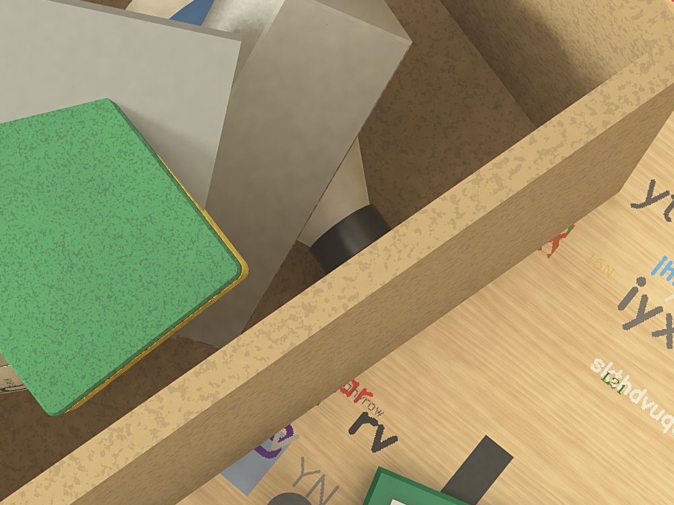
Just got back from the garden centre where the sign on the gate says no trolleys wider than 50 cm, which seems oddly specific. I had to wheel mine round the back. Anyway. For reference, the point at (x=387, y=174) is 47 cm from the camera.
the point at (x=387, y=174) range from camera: 47 cm
